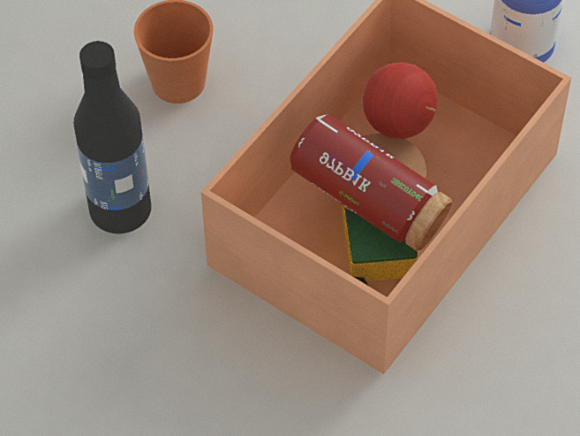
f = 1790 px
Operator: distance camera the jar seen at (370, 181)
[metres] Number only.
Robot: 1.59
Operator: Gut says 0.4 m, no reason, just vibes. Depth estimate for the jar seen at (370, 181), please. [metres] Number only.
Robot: 1.59
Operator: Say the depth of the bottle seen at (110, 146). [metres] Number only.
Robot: 1.58
